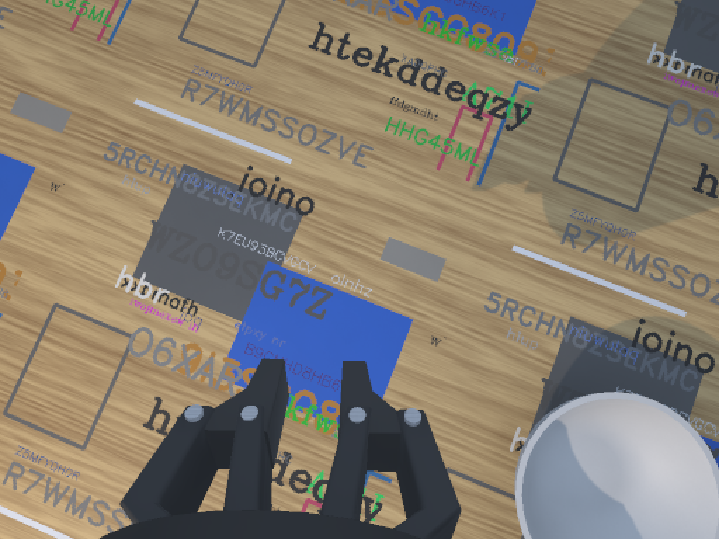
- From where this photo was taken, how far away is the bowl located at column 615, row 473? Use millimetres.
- Roughly 194 mm
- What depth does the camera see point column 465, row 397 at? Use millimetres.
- Roughly 202 mm
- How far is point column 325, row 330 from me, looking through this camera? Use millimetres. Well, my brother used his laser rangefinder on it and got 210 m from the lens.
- I think there's been a mix-up: it looks like 207 mm, not 210 m.
